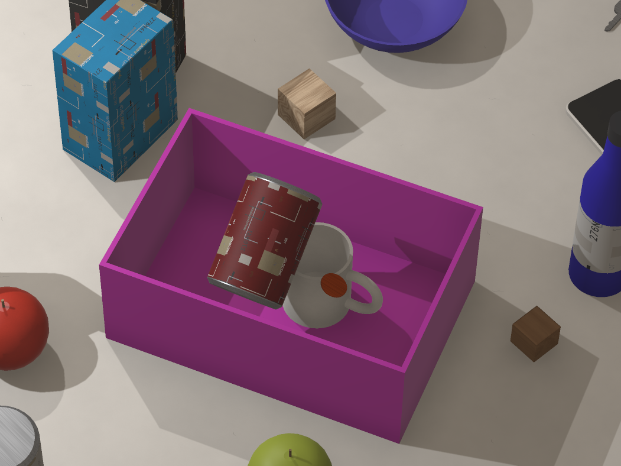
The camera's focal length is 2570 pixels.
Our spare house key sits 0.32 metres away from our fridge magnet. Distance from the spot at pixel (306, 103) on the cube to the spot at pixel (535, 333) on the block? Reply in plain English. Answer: Straight-line distance, the spot at pixel (535, 333) on the block to the spot at pixel (306, 103) on the cube: 0.34 metres.
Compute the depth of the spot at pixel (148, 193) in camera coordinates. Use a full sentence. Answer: The spot at pixel (148, 193) is at a depth of 2.4 metres.
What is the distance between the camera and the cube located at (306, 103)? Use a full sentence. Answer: Seen from the camera, the cube located at (306, 103) lies at a depth of 2.56 metres.
